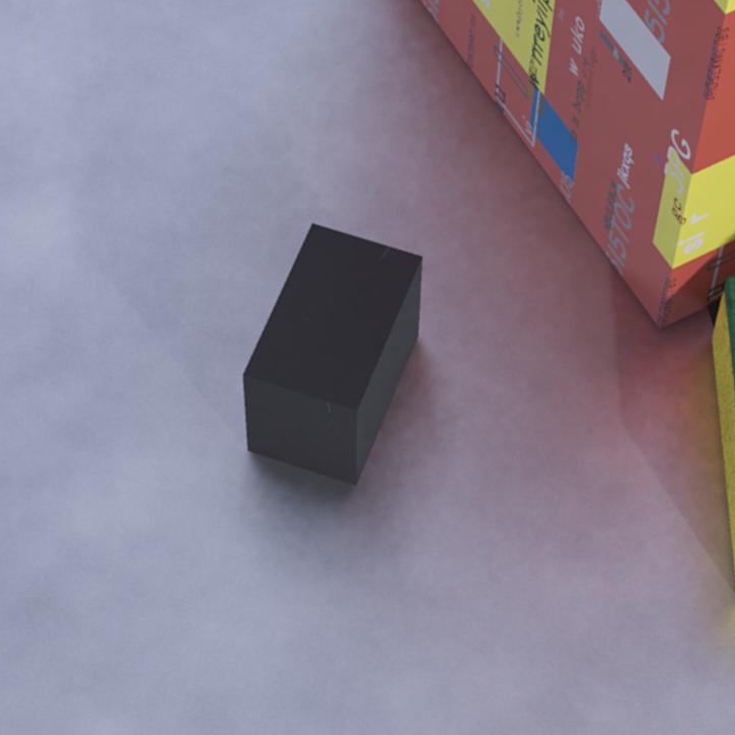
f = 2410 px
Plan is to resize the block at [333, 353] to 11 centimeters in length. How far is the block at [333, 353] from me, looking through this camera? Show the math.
Actual size ≈ 7.7 cm
Edge pixels: (285, 463), (377, 243)
Size in the image = √((377 - 285)² + (463 - 243)²) = 238 px
Depth = focal length · actual size / size in the image = 2410 · 7.7 / 238 = 78.0 cm
